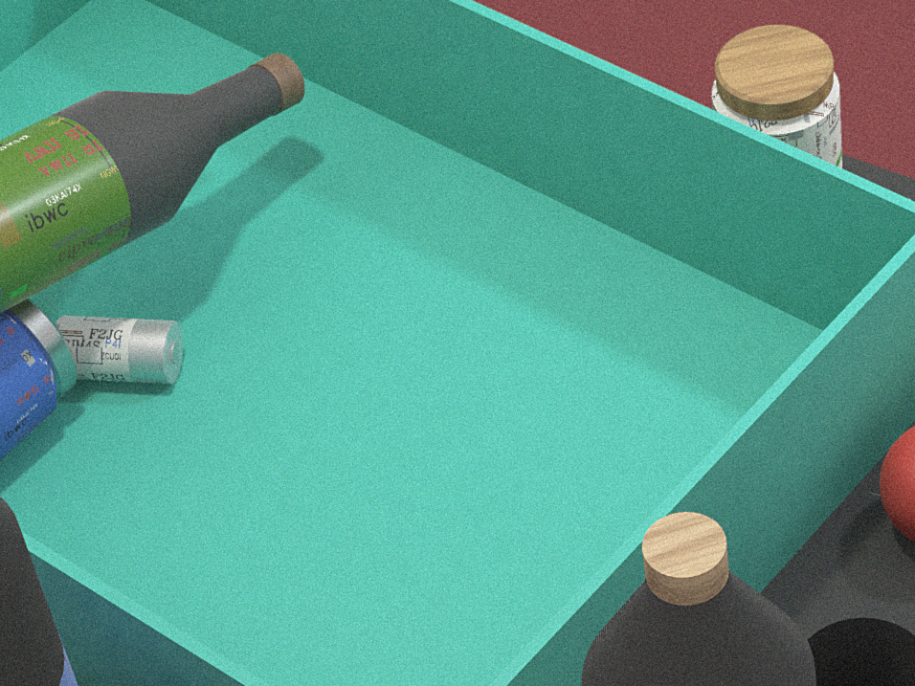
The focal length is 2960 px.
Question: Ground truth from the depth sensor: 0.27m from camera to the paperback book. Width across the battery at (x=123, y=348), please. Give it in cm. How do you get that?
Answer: Depth ≈ 153.4 cm
Endpoints: (117, 380), (120, 319)
Apparent span = √((120 - 117)² + (380 - 319)²) = 61 px
Physical span = depth × apparent span / focal length = 153.4 × 61 / 2960 = 3.2 cm
